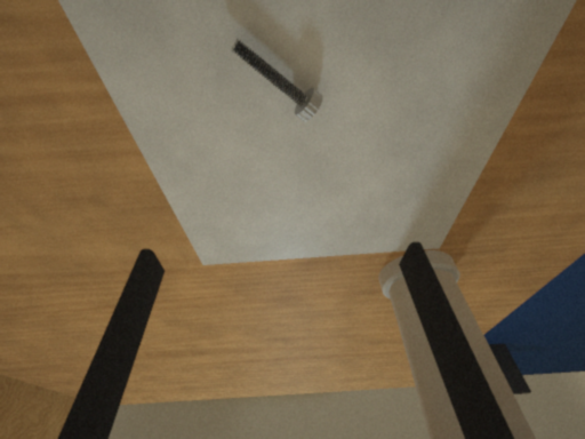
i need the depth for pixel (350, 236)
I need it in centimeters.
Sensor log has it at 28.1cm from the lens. 28.1
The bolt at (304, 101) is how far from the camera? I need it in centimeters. 16.4
